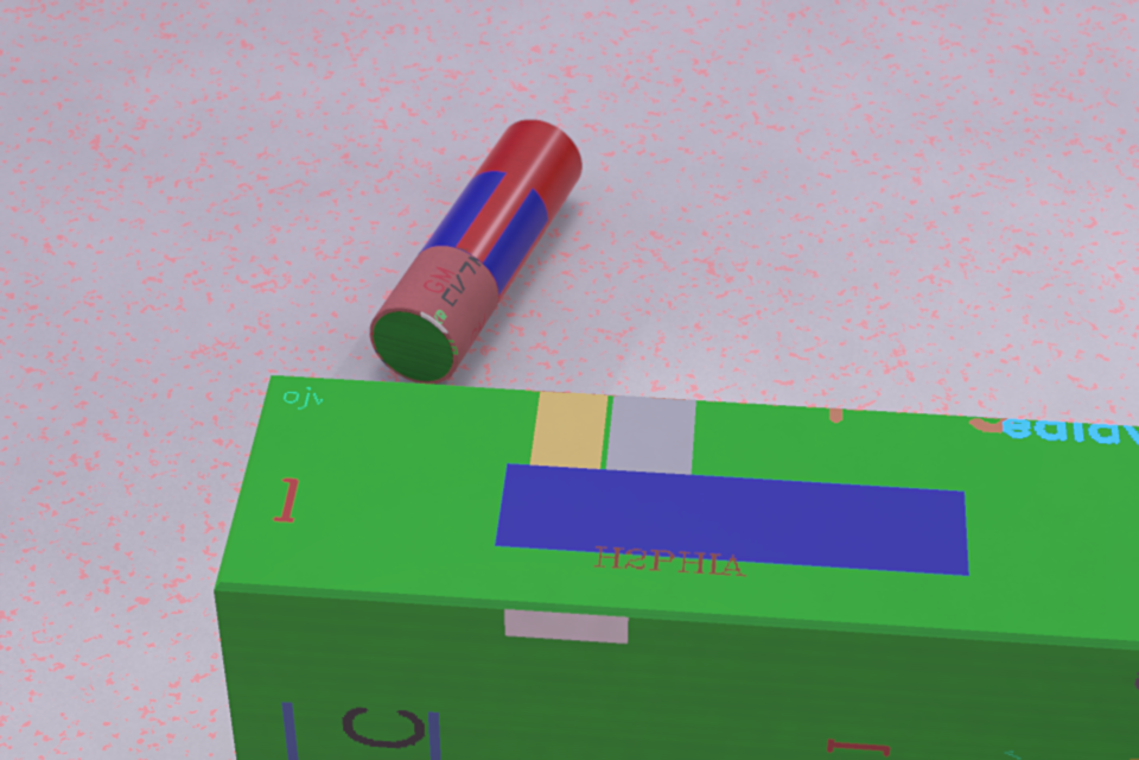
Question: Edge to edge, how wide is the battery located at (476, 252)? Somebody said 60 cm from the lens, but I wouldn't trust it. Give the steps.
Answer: Distance: about 47.0 cm
Edge pixels: (439, 225), (515, 276)
Size in the image = sqrt((515 - 439)^2 + (276 - 225)^2) = 92 px
Focal length: about 2430 px
True size = distance * size in the image / focal length = 47.0 * 92 / 2430 = 1.8 cm
